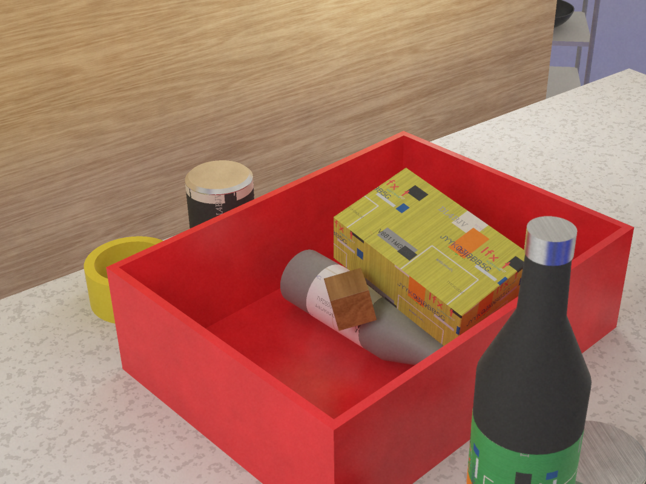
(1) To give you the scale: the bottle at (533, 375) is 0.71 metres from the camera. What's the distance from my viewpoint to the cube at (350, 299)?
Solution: 1.027 metres from the camera.
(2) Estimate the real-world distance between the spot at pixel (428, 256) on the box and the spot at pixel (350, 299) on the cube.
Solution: Straight line: 0.093 metres.
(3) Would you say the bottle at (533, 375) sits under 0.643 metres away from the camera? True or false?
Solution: false
